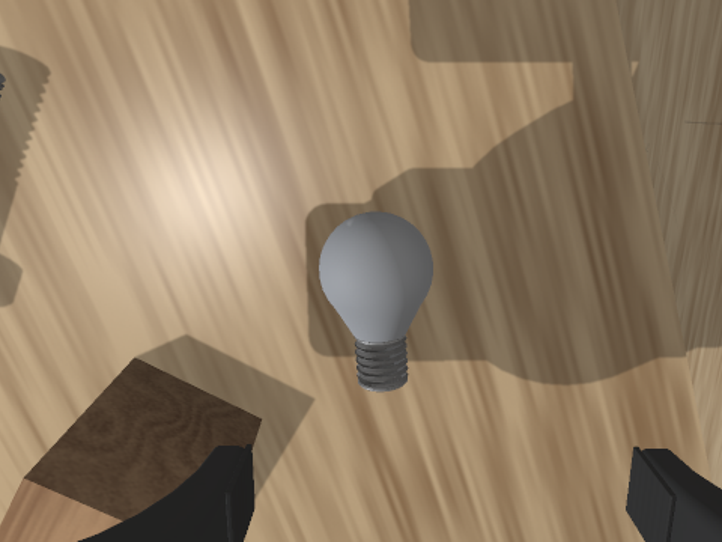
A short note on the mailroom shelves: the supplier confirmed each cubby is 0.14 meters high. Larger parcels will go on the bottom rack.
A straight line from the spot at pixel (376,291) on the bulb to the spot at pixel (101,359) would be 0.088 meters long.
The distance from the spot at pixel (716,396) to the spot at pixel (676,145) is 0.08 meters.
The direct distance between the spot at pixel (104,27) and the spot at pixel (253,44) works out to 0.037 meters.
